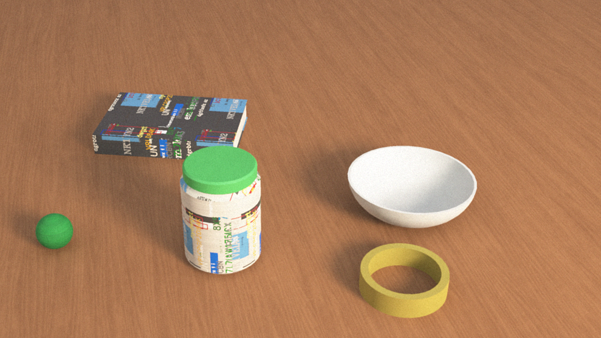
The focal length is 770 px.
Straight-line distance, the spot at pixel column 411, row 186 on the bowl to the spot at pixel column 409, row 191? 1.2cm.
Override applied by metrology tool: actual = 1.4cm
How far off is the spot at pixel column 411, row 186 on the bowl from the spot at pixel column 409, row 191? 1.4cm.
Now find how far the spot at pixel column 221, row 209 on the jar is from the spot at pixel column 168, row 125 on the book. 36.7cm.
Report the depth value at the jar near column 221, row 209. 92.5cm.
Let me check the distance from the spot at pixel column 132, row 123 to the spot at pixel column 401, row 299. 56.8cm.
